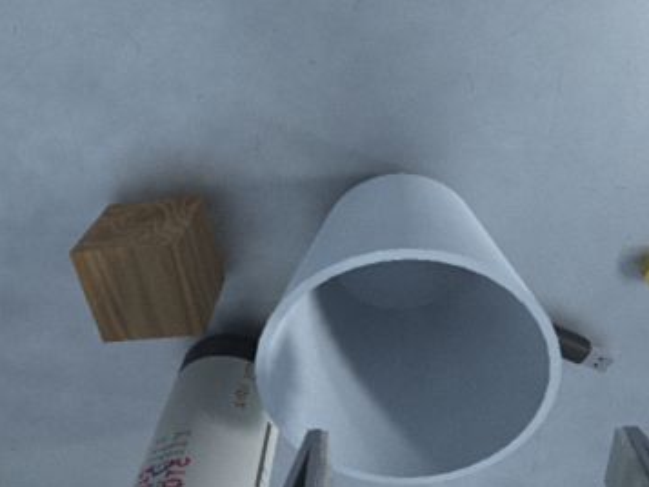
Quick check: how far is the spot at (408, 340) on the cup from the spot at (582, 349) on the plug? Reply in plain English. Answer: Just about 2.9 inches.
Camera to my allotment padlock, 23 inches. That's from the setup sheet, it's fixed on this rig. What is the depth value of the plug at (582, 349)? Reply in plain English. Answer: The depth is 10.1 inches.
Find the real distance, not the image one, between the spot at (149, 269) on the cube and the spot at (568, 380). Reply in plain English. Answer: Roughly 7.2 inches.
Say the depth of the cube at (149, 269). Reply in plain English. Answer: 8.7 inches.
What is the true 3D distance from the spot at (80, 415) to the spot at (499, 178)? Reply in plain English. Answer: Close to 8.6 inches.
